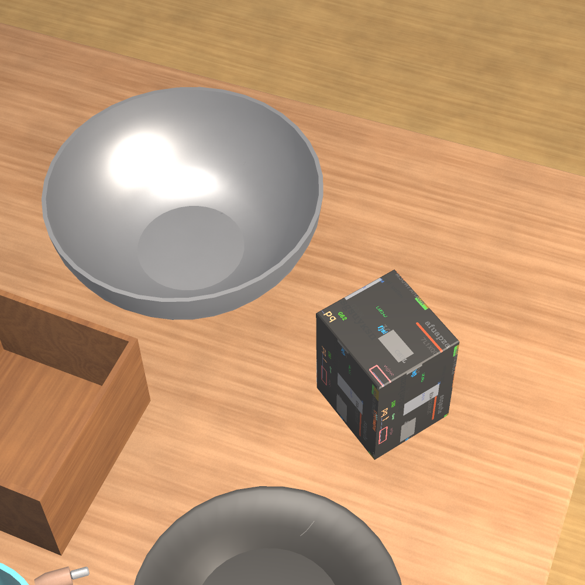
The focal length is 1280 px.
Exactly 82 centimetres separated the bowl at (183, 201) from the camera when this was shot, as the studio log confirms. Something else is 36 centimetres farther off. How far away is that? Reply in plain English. Going by the figure you gave, it's 118 centimetres.
